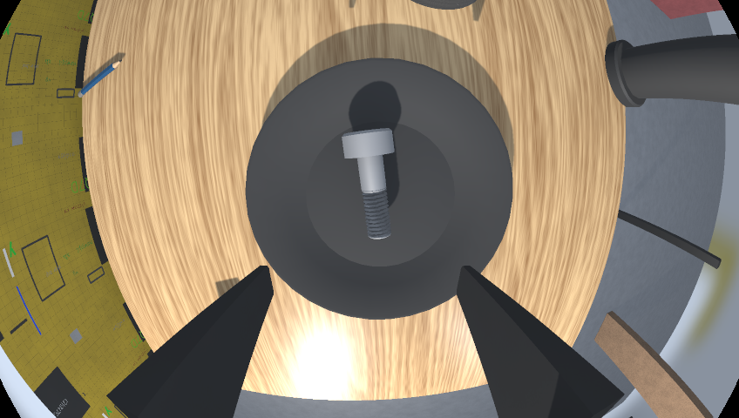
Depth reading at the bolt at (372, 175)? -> 18.3cm from the camera.
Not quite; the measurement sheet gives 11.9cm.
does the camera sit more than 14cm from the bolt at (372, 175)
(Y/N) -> N
